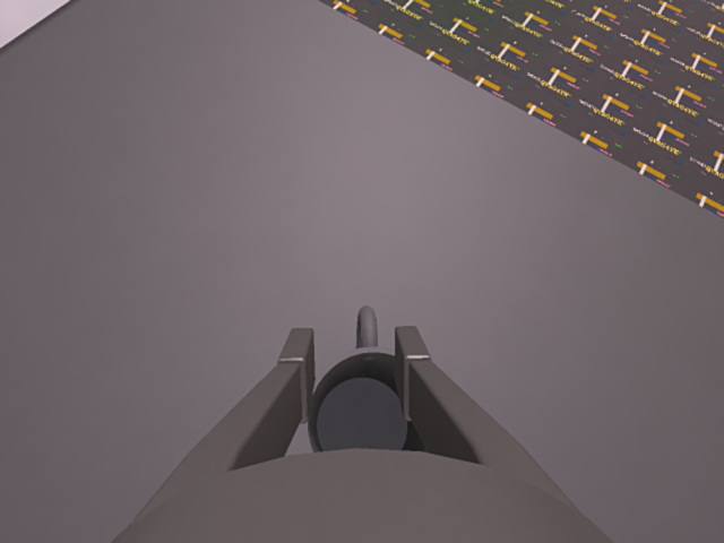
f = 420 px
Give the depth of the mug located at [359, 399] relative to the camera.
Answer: ~12.7 in
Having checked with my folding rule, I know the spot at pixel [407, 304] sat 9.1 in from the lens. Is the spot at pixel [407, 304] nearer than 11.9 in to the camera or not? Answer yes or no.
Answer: yes
